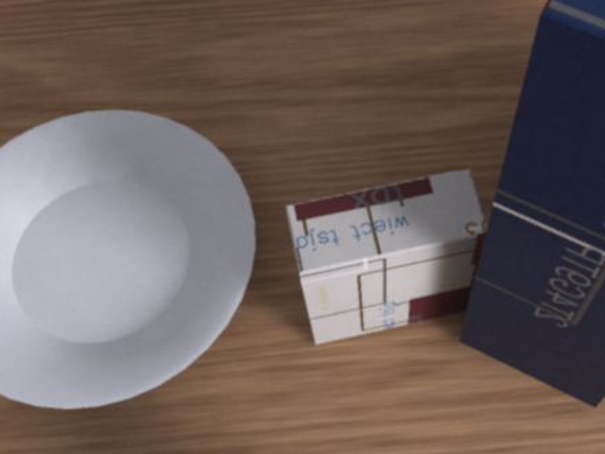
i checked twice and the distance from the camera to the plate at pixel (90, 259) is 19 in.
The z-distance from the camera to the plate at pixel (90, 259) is 19 in.
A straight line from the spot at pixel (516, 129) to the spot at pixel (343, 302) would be 6.7 in long.
